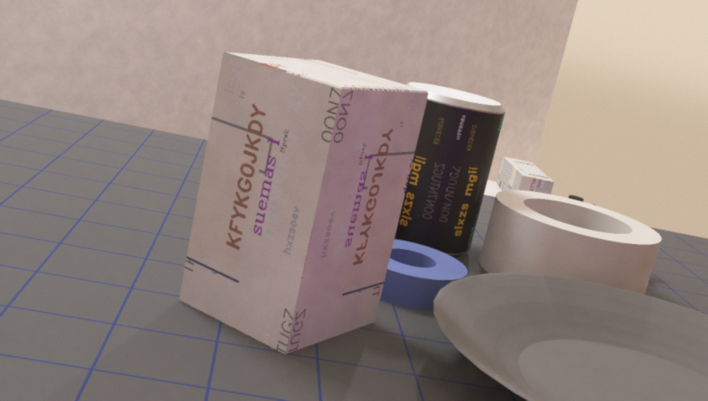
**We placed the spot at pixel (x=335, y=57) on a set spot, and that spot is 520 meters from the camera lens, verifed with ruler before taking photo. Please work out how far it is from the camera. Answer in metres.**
It looks closer to 4.787 meters, so I'd double-check that 520 meters.

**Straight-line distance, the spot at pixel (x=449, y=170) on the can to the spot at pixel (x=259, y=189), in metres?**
0.217 meters

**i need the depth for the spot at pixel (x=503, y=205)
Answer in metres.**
0.598 meters

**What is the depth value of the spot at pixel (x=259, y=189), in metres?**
0.406 meters

